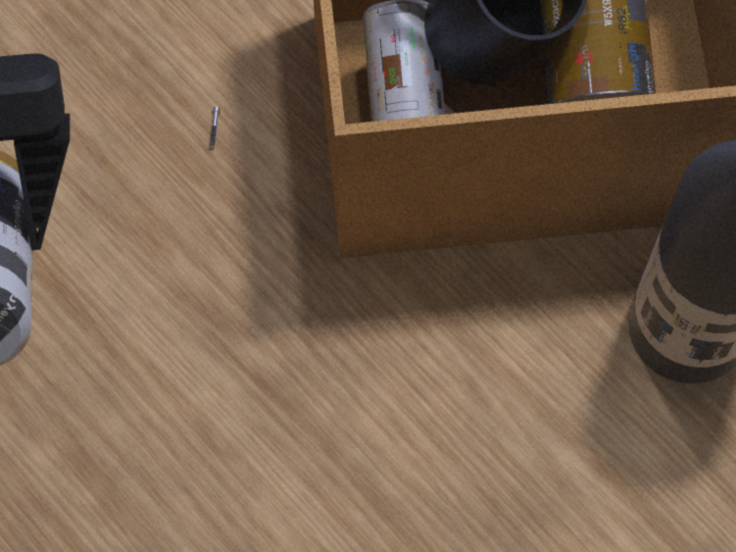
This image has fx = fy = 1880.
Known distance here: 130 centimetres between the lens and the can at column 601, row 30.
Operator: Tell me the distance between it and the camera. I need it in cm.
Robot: 130 centimetres
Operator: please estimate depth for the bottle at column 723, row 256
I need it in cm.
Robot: 114.9 centimetres
